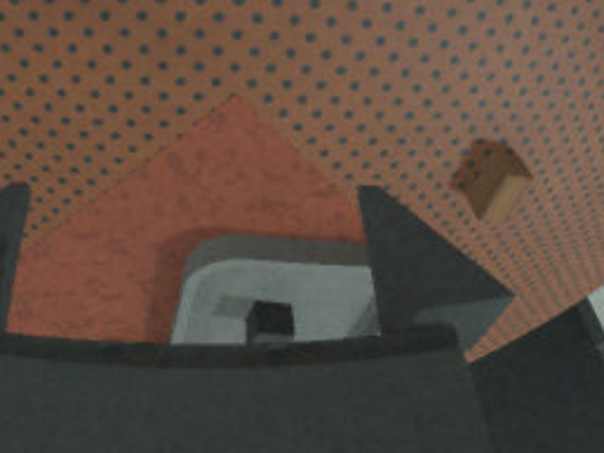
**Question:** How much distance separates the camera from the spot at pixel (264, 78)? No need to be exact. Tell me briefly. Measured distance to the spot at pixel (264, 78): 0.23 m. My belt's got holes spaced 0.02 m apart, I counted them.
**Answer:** 0.23 m.

